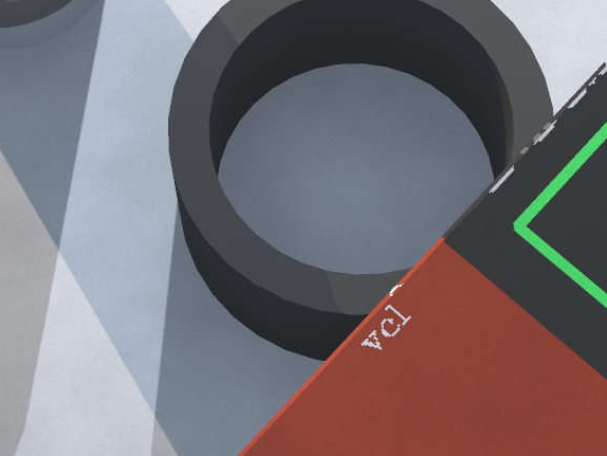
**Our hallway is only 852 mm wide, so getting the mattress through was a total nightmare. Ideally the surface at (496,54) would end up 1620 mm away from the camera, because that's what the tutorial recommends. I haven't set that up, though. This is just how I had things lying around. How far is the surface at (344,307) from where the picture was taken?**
Roughly 466 mm from the viewpoint.

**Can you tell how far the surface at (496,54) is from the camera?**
487 mm.

